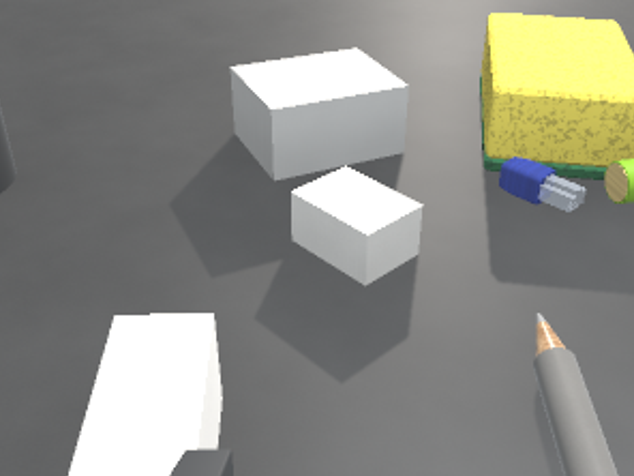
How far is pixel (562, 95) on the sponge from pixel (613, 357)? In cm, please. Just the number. 12.5
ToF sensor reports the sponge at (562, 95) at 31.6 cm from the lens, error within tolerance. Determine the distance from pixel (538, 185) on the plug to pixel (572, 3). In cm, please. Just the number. 30.3
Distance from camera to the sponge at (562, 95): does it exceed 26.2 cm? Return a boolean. true
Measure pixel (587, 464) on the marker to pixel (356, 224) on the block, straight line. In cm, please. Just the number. 11.2
